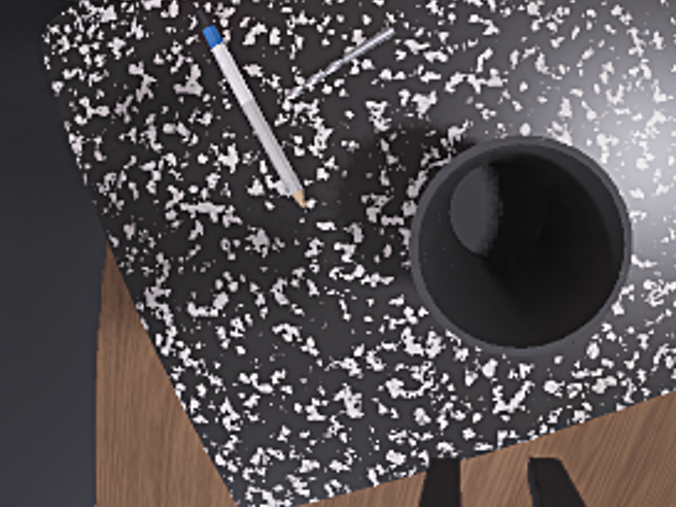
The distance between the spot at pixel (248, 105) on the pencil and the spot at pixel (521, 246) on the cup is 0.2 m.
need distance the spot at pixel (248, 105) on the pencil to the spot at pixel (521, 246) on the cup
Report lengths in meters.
0.2 m
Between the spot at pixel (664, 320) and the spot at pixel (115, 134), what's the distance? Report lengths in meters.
0.413 m
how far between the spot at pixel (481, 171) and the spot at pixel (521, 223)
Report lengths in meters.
0.042 m
